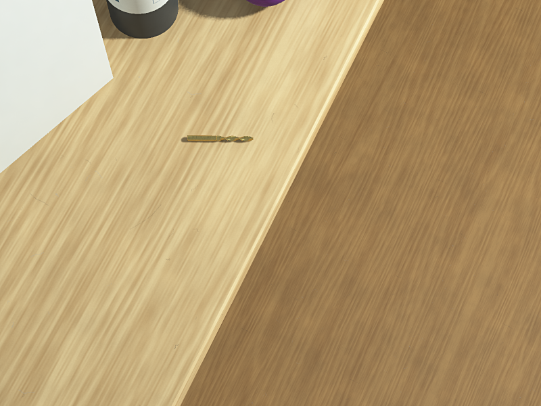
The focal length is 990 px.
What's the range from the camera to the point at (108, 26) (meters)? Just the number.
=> 0.855
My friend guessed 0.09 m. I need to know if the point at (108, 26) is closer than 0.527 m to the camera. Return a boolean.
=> False
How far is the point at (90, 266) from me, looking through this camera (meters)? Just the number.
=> 0.777
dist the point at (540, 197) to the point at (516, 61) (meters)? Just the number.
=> 0.267
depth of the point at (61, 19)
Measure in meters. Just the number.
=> 0.712
